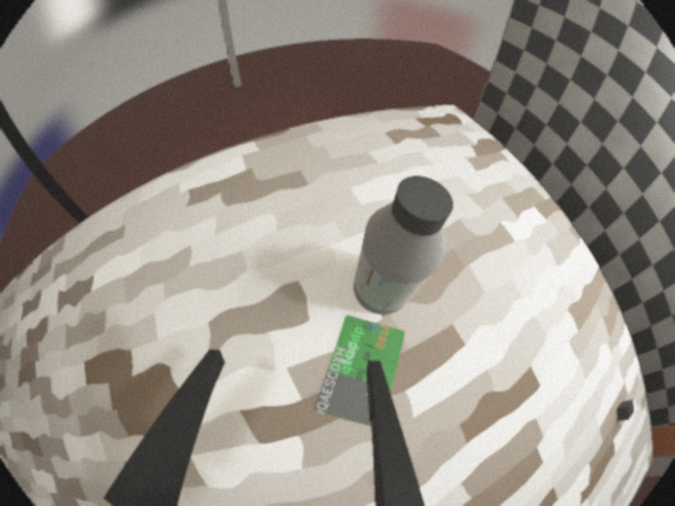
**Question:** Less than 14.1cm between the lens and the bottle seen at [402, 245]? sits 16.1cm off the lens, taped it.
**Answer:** No.

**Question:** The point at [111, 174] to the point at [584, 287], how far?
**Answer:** About 354.2cm.

